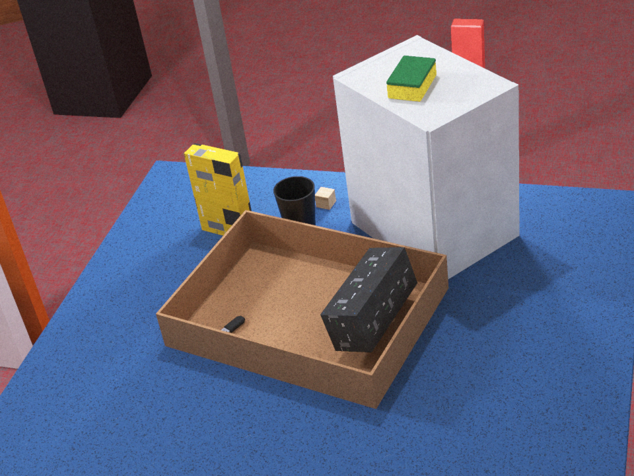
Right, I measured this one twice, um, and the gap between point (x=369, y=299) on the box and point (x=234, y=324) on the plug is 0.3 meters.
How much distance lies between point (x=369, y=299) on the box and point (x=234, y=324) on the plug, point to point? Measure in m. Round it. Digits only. 0.3
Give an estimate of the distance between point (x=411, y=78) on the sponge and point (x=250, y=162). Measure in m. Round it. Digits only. 2.4
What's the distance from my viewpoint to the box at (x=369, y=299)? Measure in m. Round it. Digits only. 1.9
